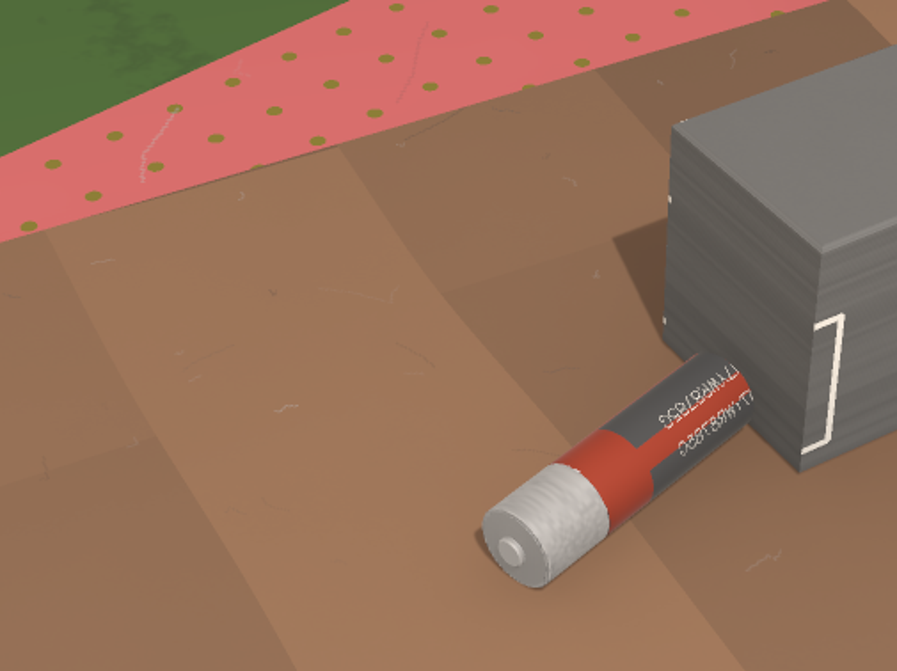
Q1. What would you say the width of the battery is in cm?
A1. 1.4 cm.

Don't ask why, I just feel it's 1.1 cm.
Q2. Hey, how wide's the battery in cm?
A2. 1.4 cm.

